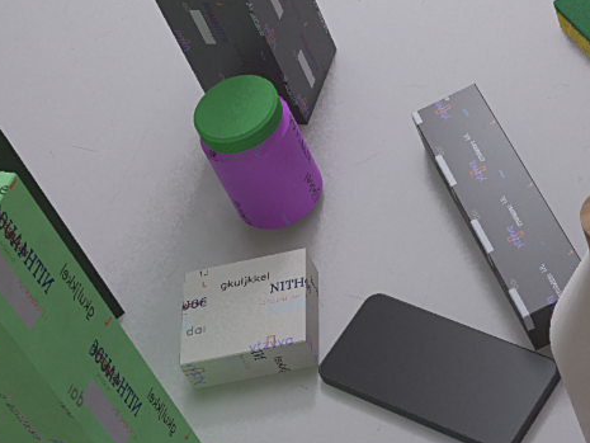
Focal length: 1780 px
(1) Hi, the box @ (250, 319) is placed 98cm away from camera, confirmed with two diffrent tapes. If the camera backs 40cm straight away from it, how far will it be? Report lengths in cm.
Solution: 138
